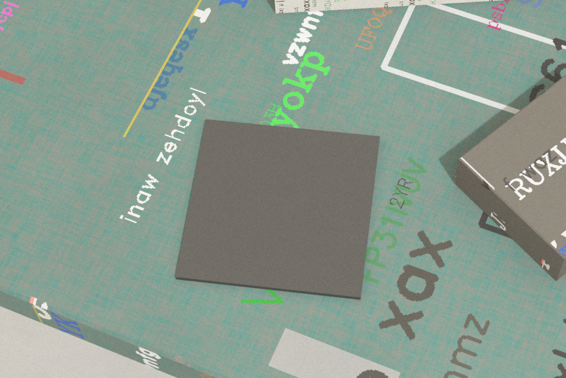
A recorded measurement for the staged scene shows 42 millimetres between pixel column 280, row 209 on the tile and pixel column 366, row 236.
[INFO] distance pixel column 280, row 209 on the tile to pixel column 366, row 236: 42 millimetres
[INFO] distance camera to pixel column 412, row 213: 601 millimetres
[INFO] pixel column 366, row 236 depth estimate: 594 millimetres
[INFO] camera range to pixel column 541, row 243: 571 millimetres
